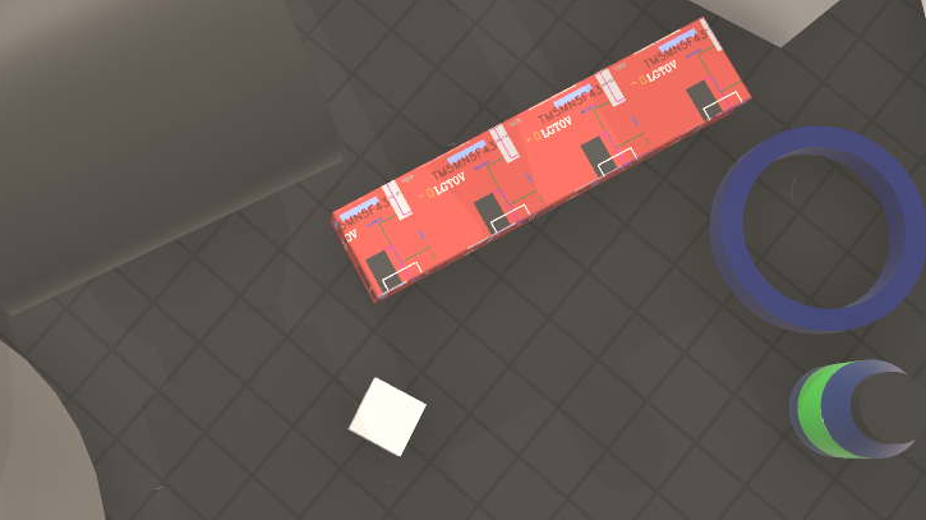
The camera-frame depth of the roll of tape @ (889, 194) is 84.7 centimeters.
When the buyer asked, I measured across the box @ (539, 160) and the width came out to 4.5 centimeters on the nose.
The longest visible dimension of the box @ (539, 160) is 19.9 centimeters.
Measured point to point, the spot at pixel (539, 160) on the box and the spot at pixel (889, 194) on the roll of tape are 17 centimeters apart.
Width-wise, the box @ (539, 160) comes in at 4.5 centimeters.
